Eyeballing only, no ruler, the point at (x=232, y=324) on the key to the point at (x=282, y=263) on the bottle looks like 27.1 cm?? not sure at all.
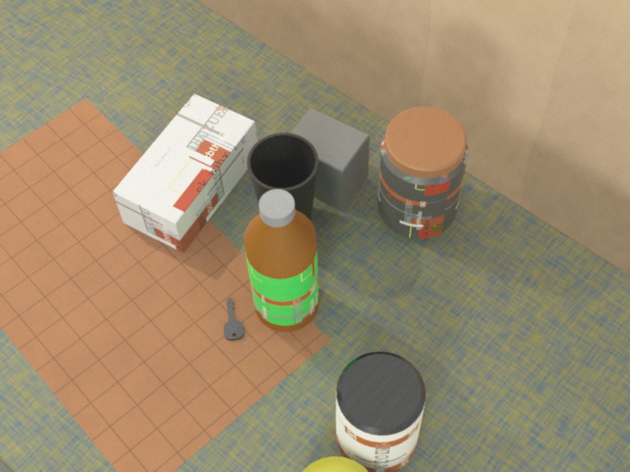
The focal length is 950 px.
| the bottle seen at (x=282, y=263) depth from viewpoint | 82.6 cm |
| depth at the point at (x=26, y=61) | 112.9 cm |
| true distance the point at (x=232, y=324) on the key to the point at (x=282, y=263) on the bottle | 13.8 cm |
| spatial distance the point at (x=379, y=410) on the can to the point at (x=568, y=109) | 51.7 cm |
